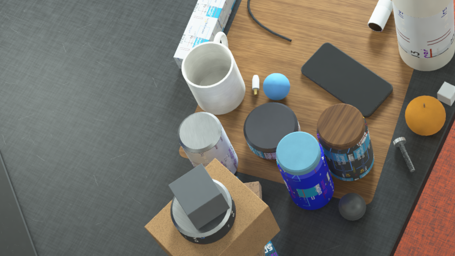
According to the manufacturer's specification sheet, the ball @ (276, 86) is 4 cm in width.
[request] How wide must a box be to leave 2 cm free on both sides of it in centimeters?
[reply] That would be 8 cm.
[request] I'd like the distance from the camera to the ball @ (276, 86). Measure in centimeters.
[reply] The range from the camera to the ball @ (276, 86) is 143 cm.
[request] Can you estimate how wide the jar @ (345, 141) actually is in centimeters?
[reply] Edge to edge, the jar @ (345, 141) spans 7 cm.
